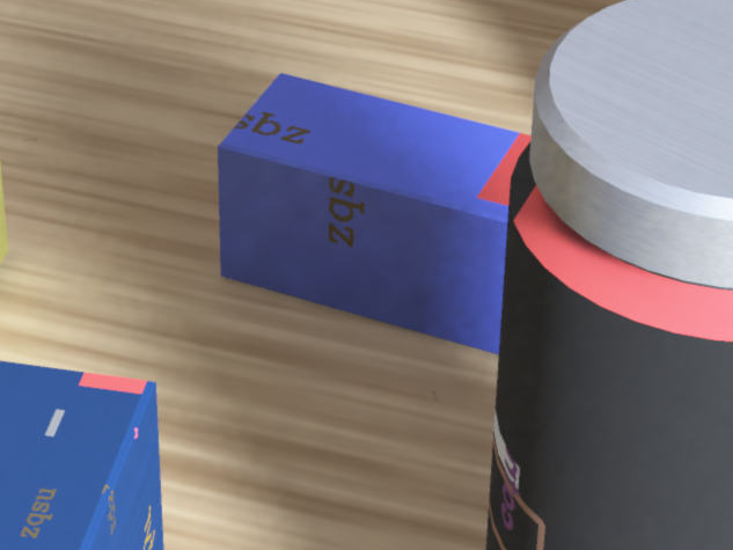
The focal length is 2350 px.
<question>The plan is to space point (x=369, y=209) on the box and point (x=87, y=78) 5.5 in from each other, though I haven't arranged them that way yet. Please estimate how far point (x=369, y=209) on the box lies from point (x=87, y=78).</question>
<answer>About 4.9 in.</answer>
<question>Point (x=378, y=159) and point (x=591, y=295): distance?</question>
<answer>About 7.4 in.</answer>
